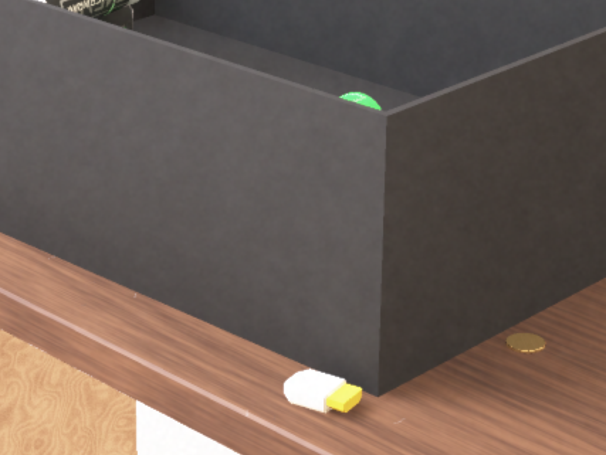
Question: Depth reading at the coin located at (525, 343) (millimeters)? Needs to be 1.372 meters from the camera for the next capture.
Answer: roughly 1224 millimetres

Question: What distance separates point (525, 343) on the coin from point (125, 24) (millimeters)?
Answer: roughly 523 millimetres

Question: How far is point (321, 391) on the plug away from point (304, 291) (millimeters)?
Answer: roughly 67 millimetres

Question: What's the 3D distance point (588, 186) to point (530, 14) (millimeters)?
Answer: roughly 278 millimetres

